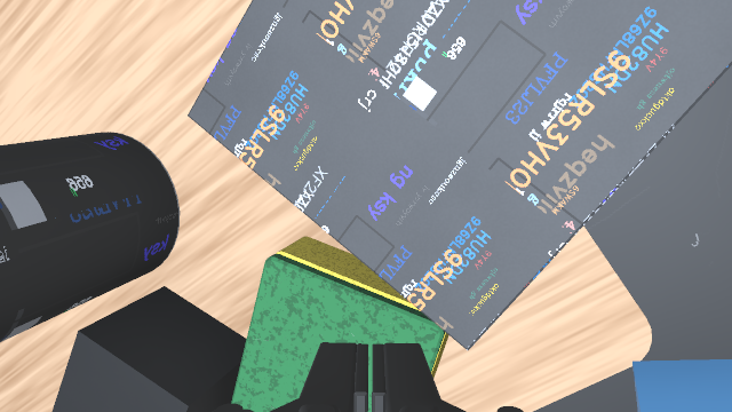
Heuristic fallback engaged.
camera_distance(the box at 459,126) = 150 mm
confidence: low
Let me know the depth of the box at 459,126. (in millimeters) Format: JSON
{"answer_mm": 179}

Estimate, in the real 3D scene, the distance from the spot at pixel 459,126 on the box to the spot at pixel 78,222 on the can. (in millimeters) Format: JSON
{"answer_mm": 134}

